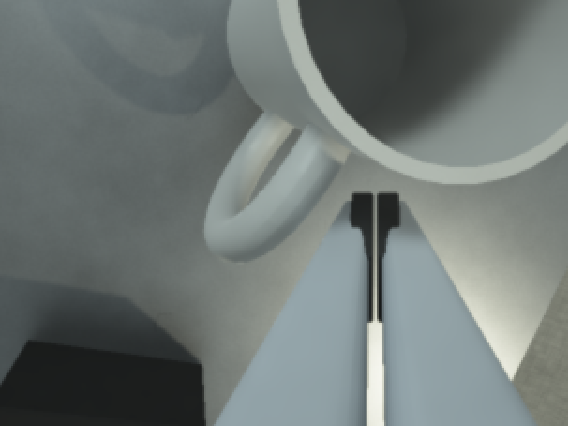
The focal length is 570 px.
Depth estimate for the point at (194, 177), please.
Depth: 201 mm.
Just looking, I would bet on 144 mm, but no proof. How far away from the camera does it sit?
I'd estimate 201 mm.
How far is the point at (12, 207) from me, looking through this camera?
Around 194 mm.
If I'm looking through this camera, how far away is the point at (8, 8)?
181 mm from the camera.
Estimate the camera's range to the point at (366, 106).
Maybe 200 mm.
